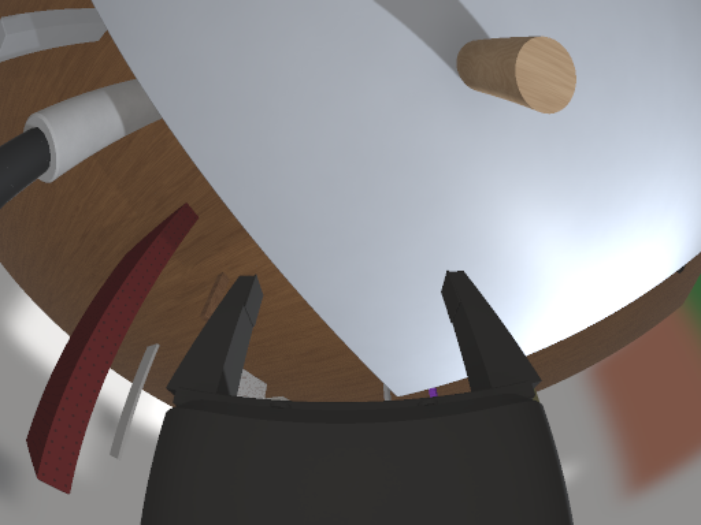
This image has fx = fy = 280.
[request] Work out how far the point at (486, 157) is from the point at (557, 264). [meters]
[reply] 0.202 m
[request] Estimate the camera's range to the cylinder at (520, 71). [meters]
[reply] 0.096 m
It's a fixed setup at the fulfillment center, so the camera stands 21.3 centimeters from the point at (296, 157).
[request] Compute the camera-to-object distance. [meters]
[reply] 0.213 m
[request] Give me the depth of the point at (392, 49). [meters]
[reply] 0.157 m
